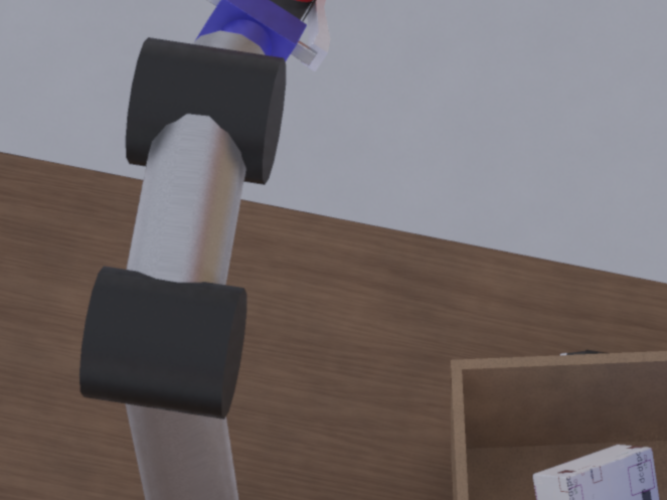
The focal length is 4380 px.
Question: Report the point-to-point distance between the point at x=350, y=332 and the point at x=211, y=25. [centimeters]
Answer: 47 centimeters

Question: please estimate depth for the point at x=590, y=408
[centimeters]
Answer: 361 centimeters

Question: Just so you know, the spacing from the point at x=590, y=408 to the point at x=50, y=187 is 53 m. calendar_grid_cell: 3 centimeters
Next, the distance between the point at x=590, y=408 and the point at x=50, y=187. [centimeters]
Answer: I think there's been a mix-up: it looks like 53 centimeters, not 53 m.

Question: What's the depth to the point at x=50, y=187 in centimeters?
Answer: 379 centimeters

